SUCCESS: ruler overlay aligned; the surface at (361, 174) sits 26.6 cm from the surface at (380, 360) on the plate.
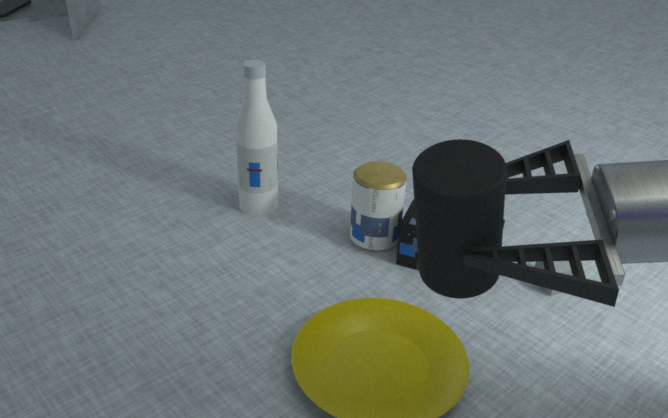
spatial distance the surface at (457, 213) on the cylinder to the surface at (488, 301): 56 cm
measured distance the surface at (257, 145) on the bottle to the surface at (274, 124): 3.9 cm
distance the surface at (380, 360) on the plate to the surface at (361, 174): 26.6 cm
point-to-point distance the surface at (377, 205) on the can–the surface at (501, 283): 19.7 cm
